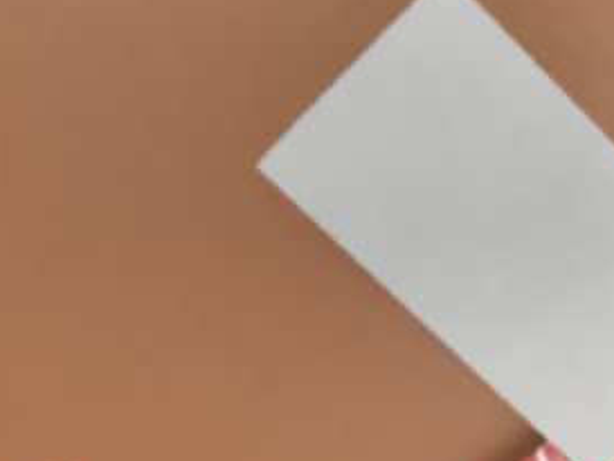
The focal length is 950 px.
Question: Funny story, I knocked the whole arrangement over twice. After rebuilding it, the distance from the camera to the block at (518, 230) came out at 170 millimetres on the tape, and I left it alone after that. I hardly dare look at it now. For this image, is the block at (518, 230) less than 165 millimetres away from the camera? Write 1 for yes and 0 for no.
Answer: 0

